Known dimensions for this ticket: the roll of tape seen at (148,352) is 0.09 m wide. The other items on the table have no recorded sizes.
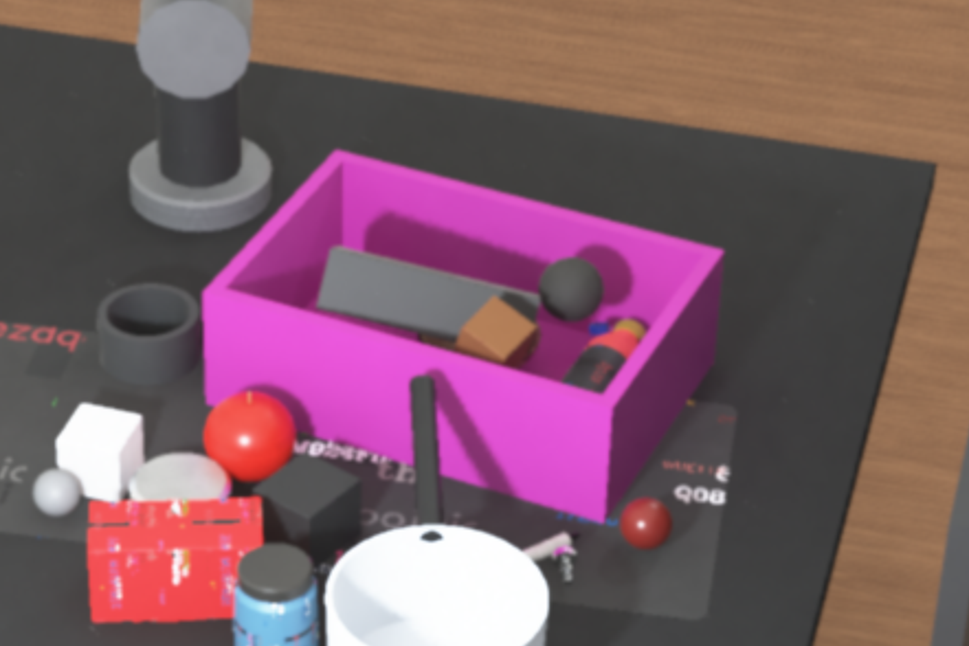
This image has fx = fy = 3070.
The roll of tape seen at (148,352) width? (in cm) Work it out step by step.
Physical size = 9.0 cm (from the question)
There's nothing to calculate: the width is 9.0 cm.
